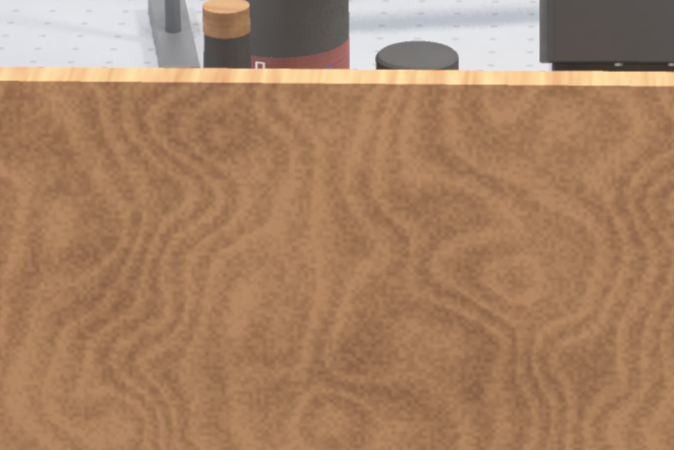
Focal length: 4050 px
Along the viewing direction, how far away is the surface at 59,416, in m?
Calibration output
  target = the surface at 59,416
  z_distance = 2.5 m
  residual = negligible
2.5

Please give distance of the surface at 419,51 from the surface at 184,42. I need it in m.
0.53

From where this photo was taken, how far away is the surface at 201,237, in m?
2.45

